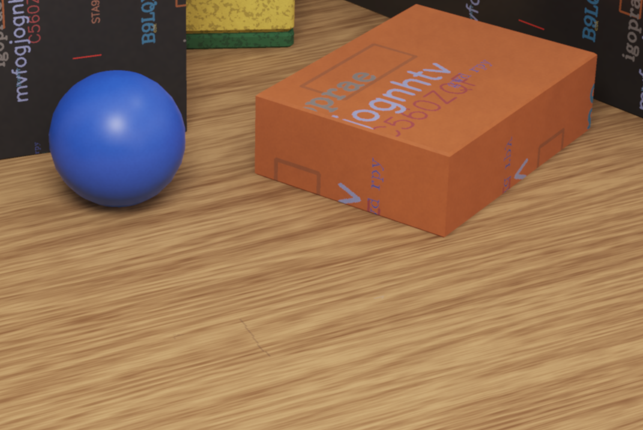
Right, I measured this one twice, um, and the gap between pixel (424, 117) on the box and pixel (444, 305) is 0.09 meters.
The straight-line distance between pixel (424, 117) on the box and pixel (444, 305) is 0.09 meters.
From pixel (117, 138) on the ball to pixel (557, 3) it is 0.23 meters.
